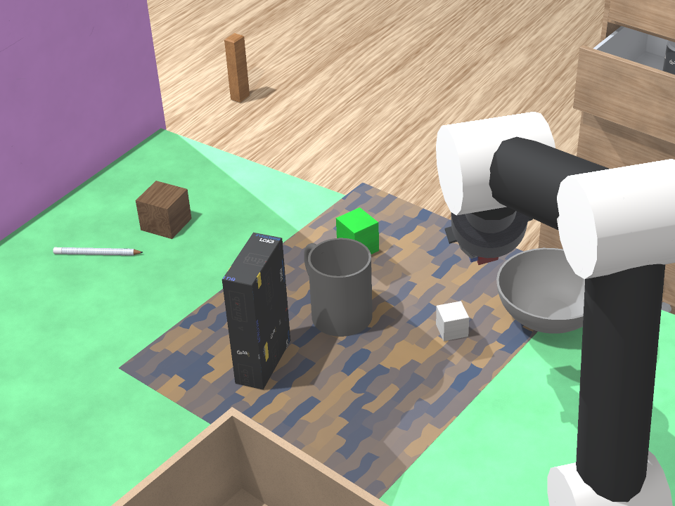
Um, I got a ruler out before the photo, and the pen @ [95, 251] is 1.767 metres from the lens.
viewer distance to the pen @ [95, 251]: 1.767 metres
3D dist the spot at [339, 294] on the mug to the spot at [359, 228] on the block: 0.18 metres
